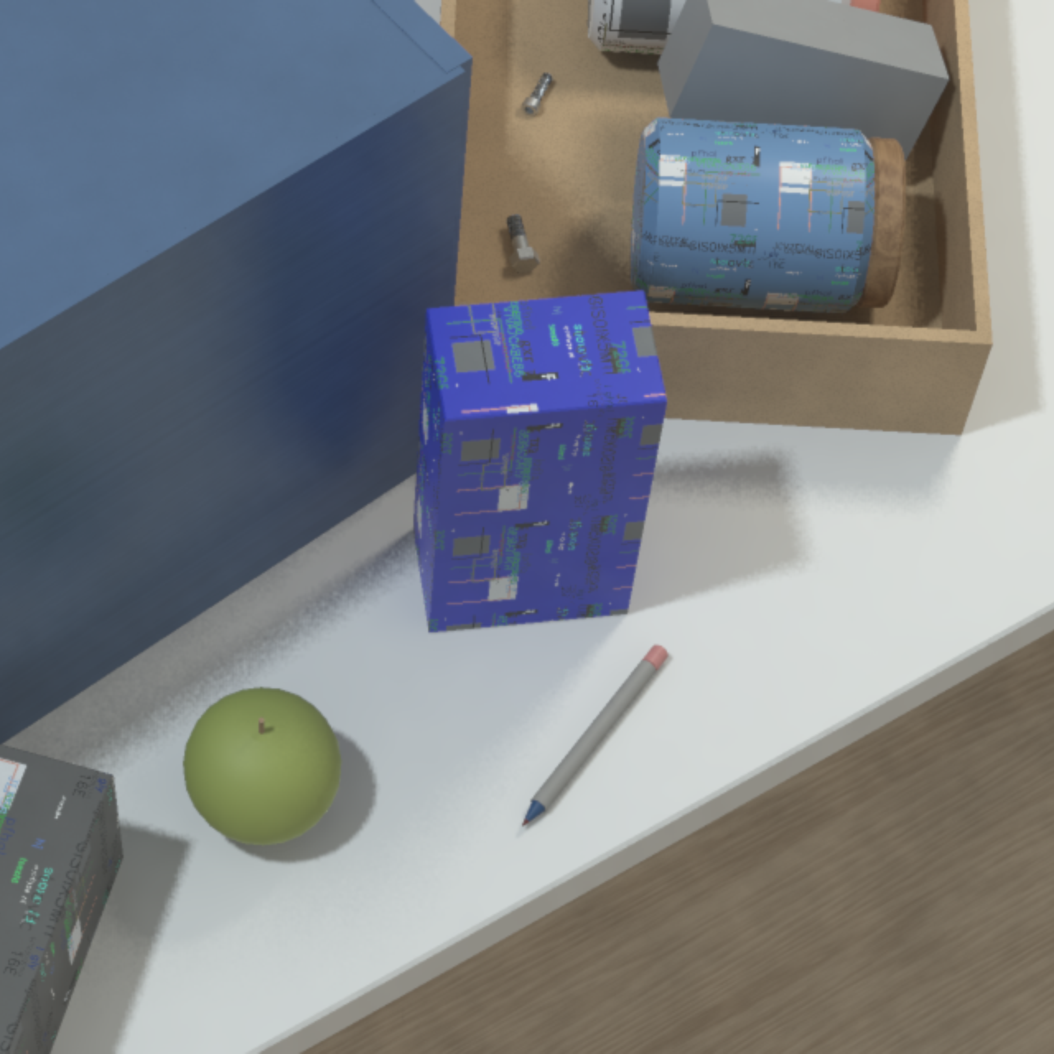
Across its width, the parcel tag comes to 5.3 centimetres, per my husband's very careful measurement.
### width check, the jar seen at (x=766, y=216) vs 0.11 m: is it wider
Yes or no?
No.

